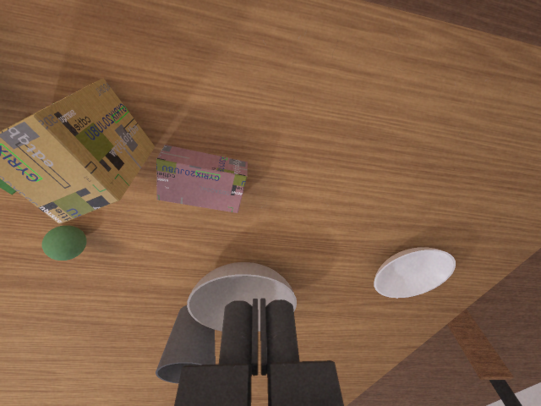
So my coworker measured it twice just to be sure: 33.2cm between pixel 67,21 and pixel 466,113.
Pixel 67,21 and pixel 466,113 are 33.2cm apart.
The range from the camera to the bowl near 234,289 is 38.5cm.
